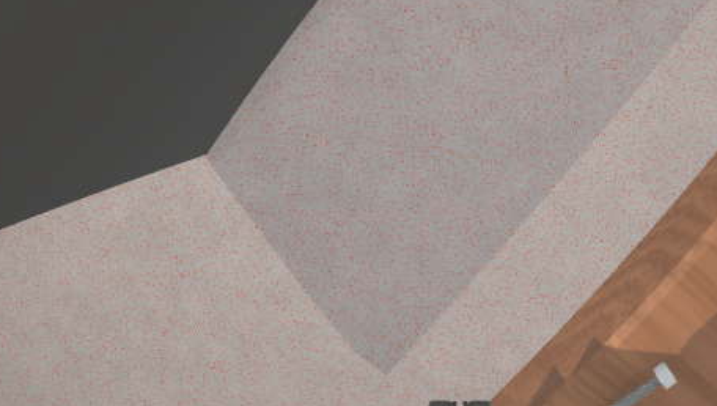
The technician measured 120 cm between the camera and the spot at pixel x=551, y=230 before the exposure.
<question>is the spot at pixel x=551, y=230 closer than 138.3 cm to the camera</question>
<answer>Yes.</answer>
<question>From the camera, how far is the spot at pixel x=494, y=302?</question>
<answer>Approximately 125.3 cm.</answer>
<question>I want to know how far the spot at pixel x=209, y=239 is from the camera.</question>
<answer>Approximately 134.1 cm.</answer>
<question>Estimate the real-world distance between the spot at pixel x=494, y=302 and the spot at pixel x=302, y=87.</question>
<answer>Approximately 58.9 cm.</answer>
